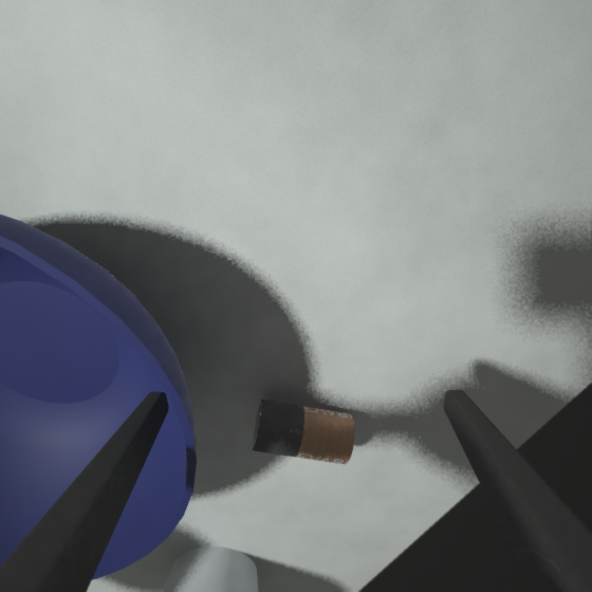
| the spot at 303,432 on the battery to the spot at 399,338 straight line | 7 centimeters |
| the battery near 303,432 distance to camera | 18 centimeters |
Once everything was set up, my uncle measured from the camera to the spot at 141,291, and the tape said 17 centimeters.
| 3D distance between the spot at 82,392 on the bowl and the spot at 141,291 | 7 centimeters |
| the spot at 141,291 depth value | 17 centimeters |
